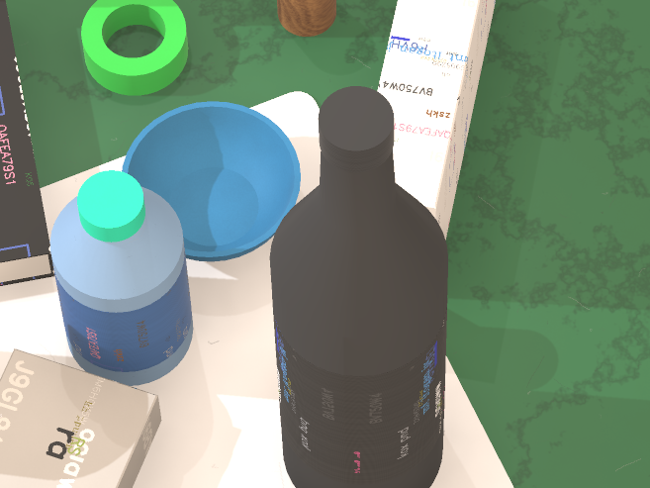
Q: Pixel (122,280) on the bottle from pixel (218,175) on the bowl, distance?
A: 0.15 meters
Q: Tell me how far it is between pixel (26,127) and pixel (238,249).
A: 0.13 meters
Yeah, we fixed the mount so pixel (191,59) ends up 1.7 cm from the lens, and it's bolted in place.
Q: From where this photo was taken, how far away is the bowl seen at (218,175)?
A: 1.67 meters
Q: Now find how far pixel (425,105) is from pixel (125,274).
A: 0.17 meters
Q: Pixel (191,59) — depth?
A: It looks closer to 1.71 meters, so I'd double-check that 1.7 cm.
